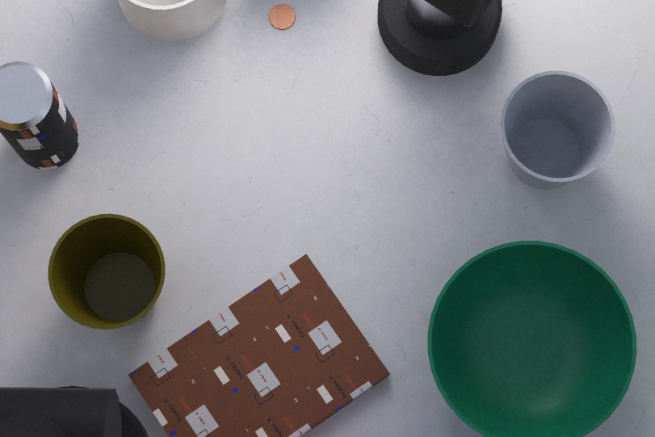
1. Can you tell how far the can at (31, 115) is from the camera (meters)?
1.21
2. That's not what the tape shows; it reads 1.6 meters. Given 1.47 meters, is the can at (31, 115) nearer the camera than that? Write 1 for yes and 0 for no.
0
